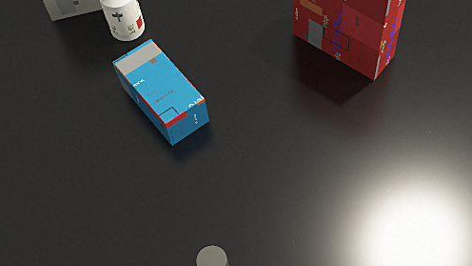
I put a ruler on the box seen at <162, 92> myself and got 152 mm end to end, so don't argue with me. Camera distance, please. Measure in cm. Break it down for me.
Physical size ≈ 15.2 cm (as stated)
Opposite edges: (129, 52), (194, 130)
Size in the image = √((194 - 129)² + (130 - 52)²) = 102 px
Focal length ≈ 690 px
Depth = focal length · physical size / size in the image = 690 · 15.2 / 102 = 102.8 cm
